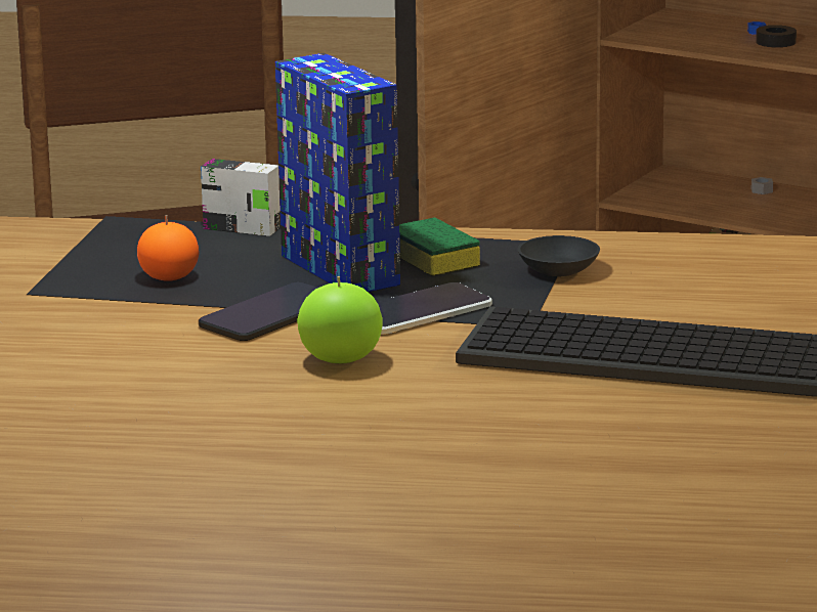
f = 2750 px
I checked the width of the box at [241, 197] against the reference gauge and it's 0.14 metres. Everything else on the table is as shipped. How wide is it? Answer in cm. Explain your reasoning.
Physical span ≈ 14.0 cm (as stated)
There's nothing to calculate: the width is 14.0 cm.
